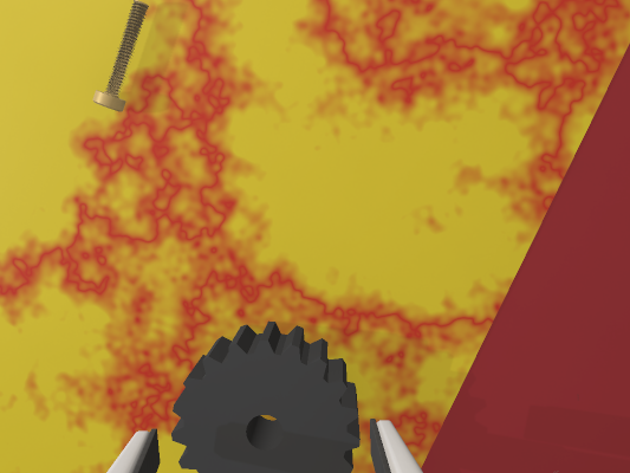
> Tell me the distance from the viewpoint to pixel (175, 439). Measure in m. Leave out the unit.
0.174
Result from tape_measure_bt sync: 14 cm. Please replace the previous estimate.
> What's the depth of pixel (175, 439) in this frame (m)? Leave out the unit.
0.14
